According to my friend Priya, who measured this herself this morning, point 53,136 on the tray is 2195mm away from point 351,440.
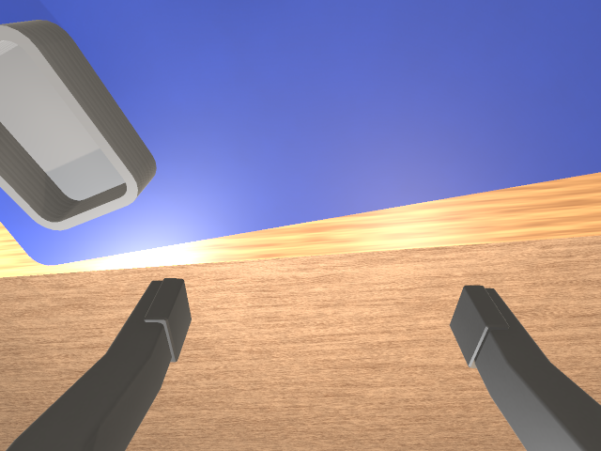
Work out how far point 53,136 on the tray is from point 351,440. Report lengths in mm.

2195mm

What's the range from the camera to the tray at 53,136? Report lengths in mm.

230mm from the camera.

